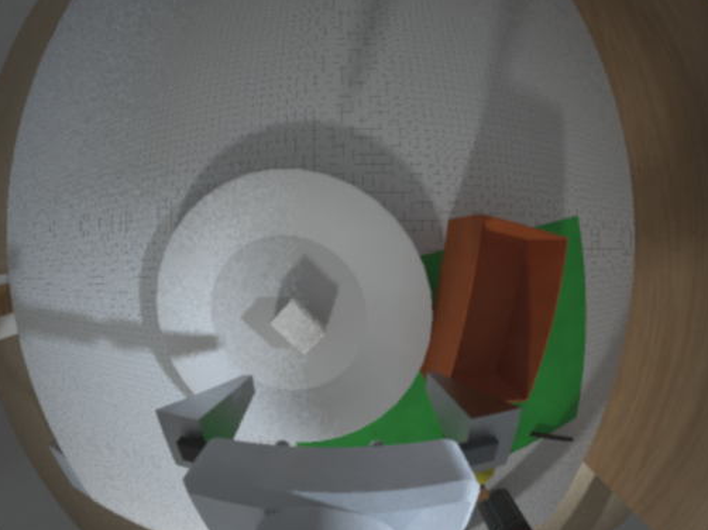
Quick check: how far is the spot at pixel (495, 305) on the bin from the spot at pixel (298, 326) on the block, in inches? about 7.4in
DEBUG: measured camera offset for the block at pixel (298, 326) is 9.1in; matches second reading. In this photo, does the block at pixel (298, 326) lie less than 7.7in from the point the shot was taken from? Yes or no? no
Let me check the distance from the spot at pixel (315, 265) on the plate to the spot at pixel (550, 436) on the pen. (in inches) about 15.9in
